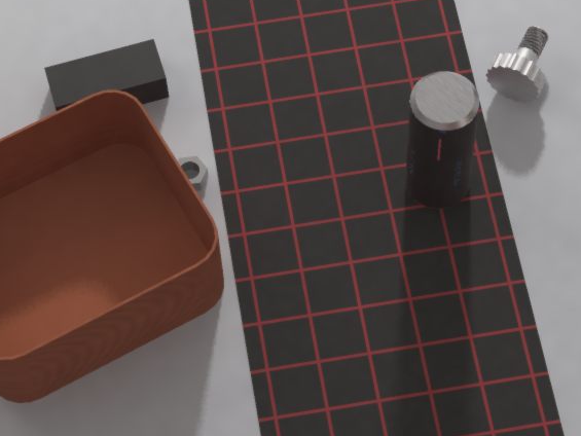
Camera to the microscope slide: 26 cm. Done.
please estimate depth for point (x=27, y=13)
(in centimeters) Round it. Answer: It's roughly 160 cm from the lens.
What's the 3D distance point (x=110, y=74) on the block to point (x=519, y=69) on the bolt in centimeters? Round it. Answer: The distance is about 34 cm.
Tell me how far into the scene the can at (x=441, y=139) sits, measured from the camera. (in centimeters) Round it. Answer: I'd say 140 cm.
